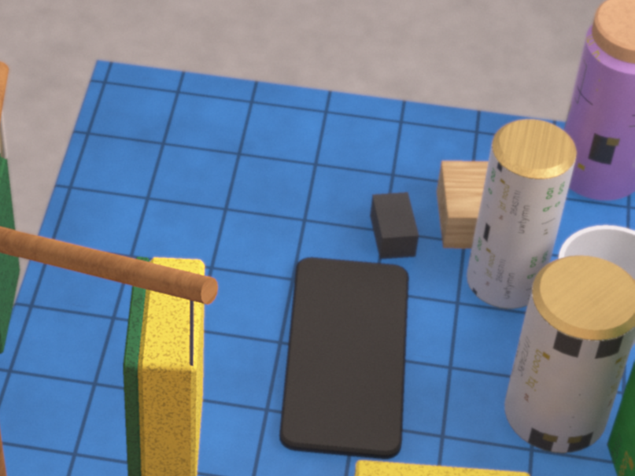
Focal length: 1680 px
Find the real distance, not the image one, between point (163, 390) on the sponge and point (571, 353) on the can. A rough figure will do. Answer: approx 39 cm
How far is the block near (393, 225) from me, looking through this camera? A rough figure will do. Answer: Looks like 116 cm.
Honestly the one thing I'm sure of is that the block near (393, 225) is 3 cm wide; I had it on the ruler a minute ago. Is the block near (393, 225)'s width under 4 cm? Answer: yes
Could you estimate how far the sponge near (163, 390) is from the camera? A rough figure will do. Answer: Depth: 68 cm.
